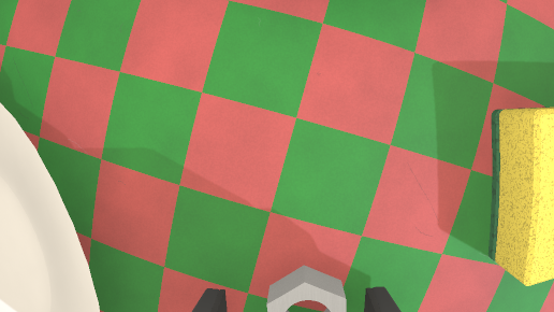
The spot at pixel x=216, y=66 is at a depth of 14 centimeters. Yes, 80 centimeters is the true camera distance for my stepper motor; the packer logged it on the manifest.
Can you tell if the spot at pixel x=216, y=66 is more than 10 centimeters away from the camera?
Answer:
Yes
